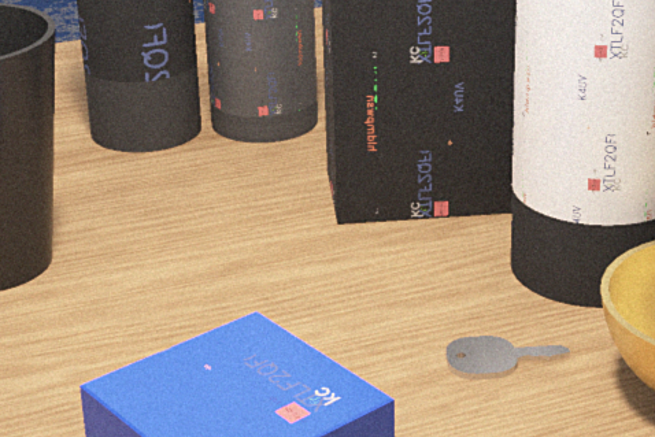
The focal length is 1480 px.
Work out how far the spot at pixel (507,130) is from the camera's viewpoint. around 27 inches
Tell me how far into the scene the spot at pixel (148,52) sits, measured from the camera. around 30 inches
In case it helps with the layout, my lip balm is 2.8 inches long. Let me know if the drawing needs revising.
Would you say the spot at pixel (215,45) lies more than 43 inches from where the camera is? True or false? false
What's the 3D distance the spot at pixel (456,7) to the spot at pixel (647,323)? around 7 inches
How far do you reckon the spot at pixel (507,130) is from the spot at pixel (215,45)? around 7 inches
